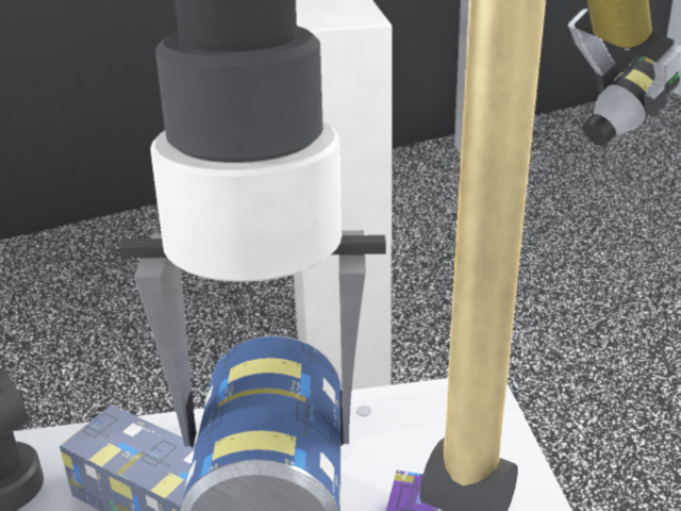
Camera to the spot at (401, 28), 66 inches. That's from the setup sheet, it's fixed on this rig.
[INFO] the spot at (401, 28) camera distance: 66 inches.
